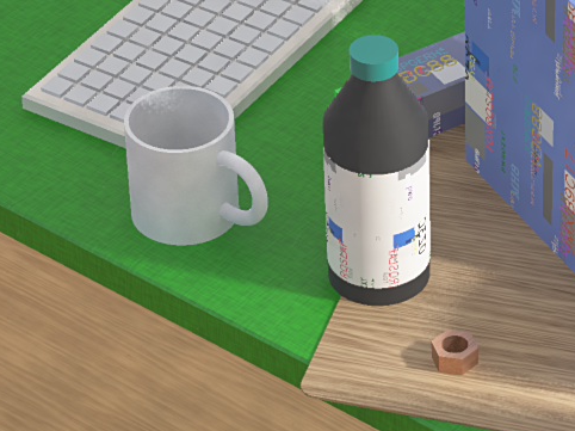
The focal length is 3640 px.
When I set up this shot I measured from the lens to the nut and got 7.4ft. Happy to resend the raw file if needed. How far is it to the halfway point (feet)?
That comes to 3.7ft.
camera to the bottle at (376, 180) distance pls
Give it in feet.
7.3ft.
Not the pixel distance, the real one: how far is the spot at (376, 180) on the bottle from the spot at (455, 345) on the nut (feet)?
0.4ft
